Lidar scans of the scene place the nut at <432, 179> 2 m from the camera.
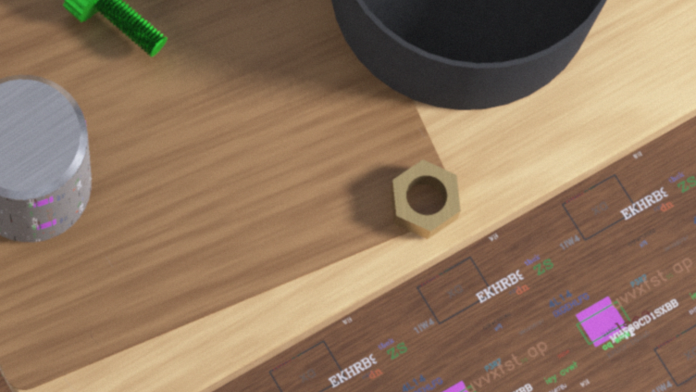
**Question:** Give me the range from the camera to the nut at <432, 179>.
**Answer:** It's 2 m, as stated.

